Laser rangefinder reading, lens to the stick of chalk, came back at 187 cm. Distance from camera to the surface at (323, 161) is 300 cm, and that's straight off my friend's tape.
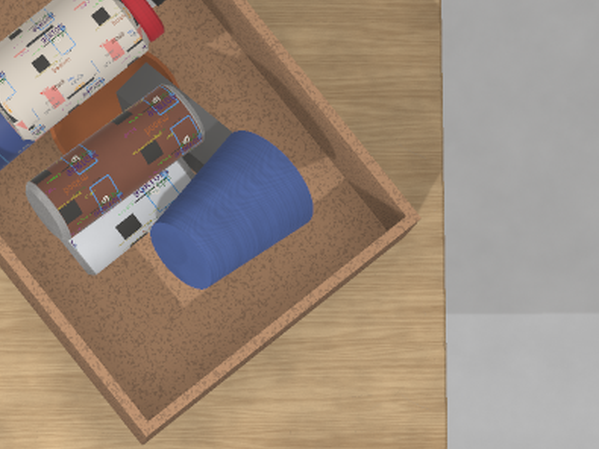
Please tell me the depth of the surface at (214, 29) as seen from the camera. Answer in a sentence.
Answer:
The camera is 300 cm from the surface at (214, 29).
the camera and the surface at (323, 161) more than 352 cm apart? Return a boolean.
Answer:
False
